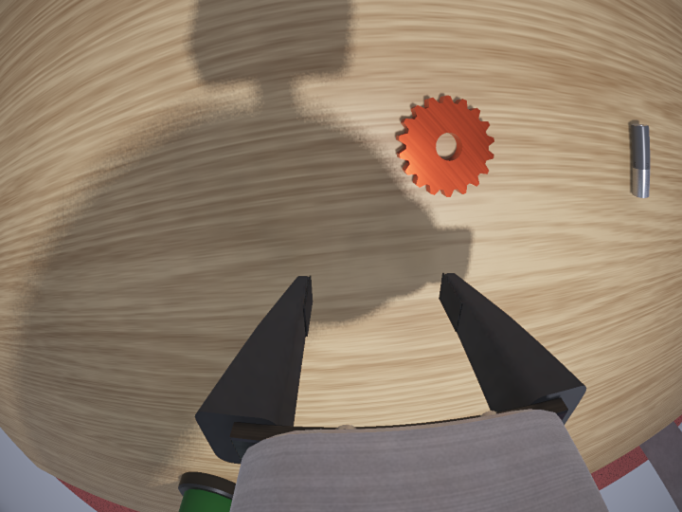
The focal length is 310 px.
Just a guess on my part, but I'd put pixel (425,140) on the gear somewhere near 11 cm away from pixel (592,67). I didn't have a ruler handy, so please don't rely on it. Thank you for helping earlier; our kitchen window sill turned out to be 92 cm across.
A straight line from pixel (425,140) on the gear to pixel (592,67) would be 13 cm long.
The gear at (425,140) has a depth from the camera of 13 cm.
